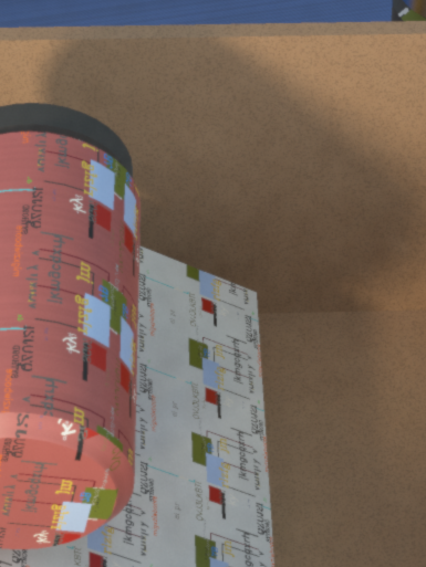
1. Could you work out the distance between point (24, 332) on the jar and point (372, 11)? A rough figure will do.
54 centimetres
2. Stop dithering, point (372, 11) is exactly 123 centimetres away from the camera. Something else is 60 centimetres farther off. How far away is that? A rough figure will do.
183 centimetres
